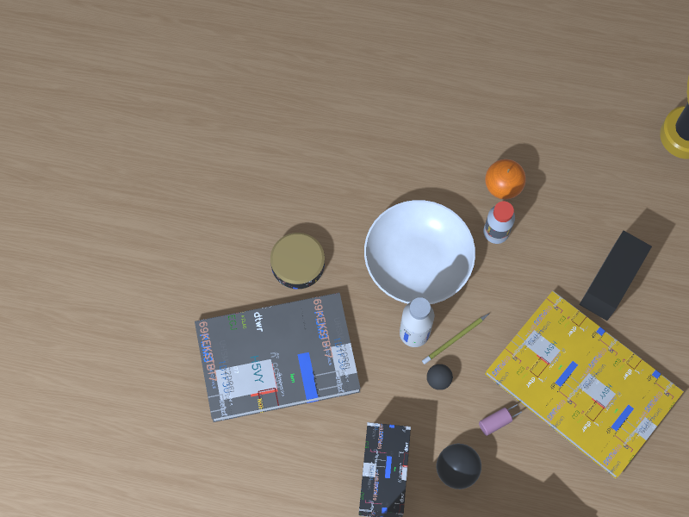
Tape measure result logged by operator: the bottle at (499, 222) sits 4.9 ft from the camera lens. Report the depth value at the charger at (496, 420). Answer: The z-distance from the camera to the charger at (496, 420) is 4.8 ft.
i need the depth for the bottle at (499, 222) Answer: In camera coordinates, the bottle at (499, 222) has a depth of 4.9 ft.
